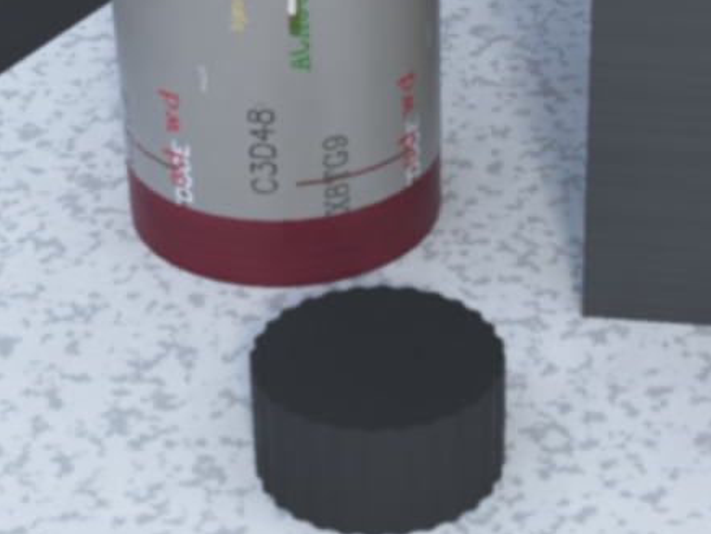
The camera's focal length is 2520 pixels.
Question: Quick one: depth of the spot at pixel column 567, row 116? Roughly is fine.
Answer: approximately 53 cm

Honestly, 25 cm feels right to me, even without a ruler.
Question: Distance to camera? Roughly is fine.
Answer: approximately 53 cm

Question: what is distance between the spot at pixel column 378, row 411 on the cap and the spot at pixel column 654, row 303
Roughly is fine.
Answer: approximately 8 cm

